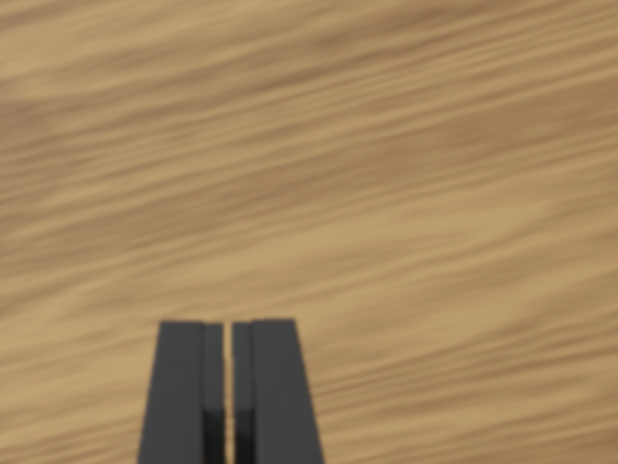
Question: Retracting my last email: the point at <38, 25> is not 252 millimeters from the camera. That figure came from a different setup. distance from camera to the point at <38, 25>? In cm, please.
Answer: 21.8

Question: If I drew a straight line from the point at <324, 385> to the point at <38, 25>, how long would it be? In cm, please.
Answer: 10.6

